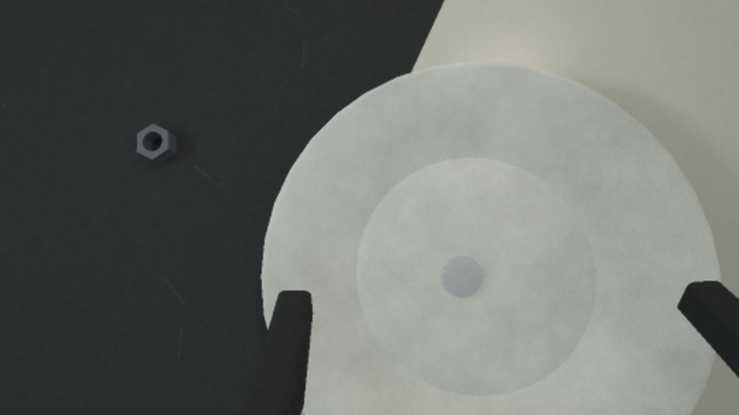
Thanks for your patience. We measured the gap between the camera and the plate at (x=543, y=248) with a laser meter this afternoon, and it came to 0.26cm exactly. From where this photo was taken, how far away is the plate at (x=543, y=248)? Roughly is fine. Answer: I think there's been a mix-up: it looks like 25cm, not 0.26cm.
